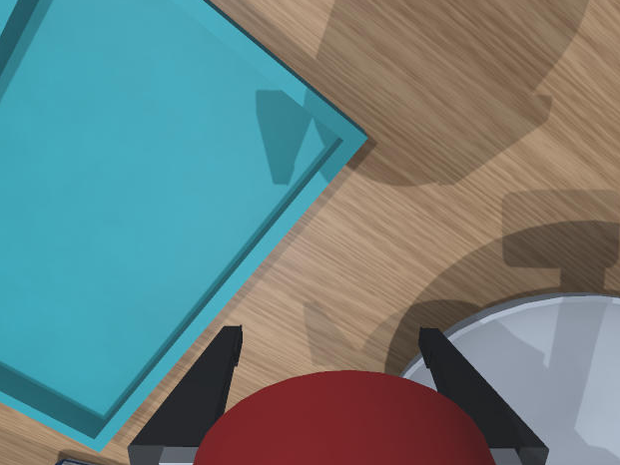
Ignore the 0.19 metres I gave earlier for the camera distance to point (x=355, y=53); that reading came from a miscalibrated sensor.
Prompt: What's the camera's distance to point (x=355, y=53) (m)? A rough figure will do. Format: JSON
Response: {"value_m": 0.21}

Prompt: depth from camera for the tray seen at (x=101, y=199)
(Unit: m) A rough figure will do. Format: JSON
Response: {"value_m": 0.24}

